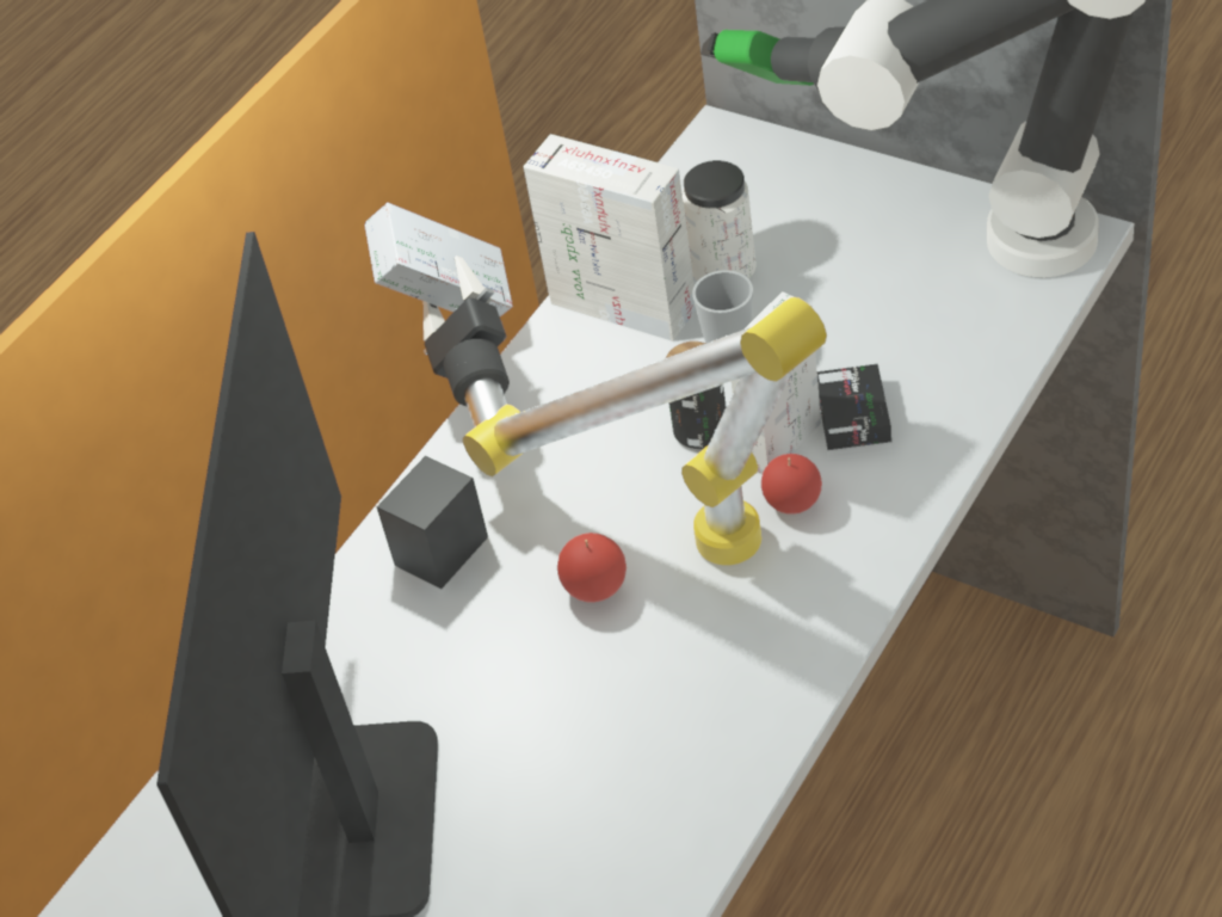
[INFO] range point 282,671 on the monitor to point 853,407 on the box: 75 centimeters
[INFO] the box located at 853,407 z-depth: 230 centimeters
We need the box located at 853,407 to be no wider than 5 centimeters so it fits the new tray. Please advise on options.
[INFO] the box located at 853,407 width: 7 centimeters
